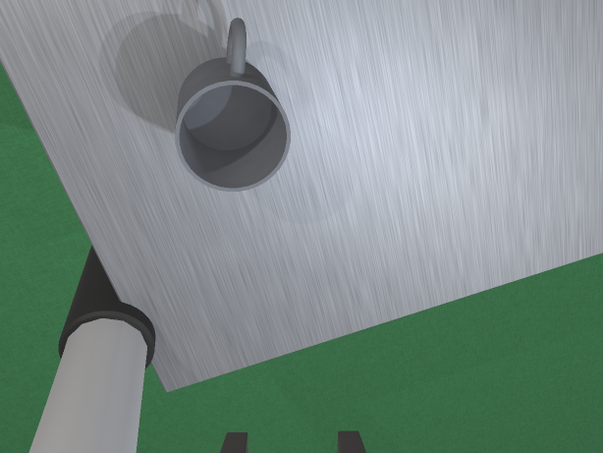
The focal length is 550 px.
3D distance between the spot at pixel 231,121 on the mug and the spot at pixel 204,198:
7.8 cm.
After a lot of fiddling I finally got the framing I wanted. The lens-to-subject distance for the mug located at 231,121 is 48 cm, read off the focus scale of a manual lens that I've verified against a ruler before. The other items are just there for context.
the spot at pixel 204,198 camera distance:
51.2 cm.
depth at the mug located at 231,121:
48 cm.
